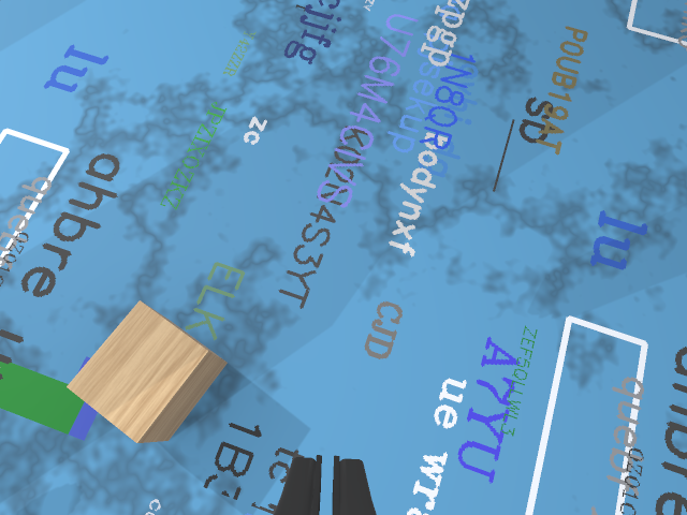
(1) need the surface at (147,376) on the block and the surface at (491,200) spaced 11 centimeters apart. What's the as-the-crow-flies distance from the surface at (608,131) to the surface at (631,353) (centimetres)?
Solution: Approximately 10.1 centimeters
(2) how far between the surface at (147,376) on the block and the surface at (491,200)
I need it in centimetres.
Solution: Approximately 15.2 centimeters
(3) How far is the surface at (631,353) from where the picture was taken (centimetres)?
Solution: Approximately 19.7 centimeters
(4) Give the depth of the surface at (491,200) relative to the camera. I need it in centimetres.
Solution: Approximately 21.7 centimeters
